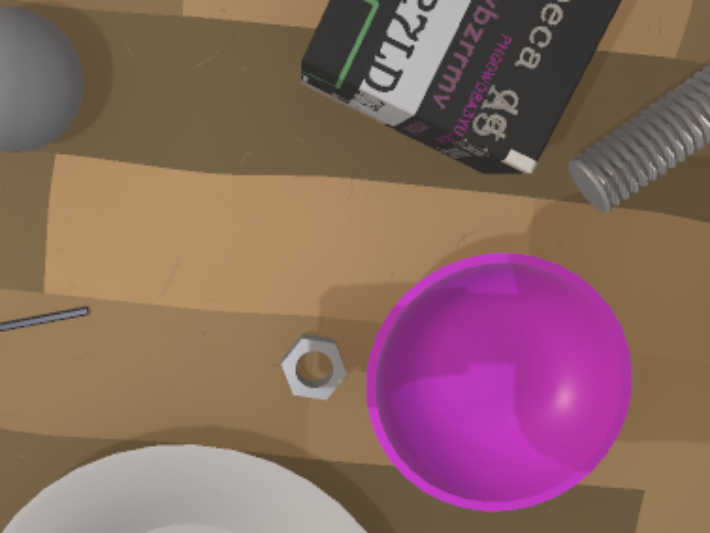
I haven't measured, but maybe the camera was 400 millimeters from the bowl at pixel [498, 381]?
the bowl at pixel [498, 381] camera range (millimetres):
298
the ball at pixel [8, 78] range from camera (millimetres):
241
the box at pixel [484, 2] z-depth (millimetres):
229
